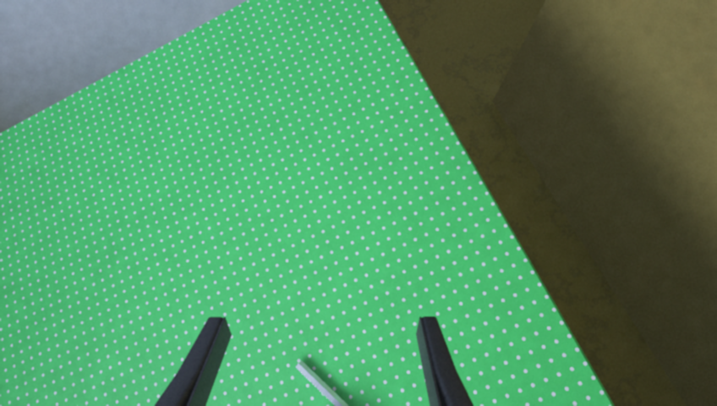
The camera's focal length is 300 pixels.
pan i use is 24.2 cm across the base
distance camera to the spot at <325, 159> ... 25.7 cm
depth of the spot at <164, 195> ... 27.5 cm
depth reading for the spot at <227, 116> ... 28.1 cm
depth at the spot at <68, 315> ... 26.7 cm
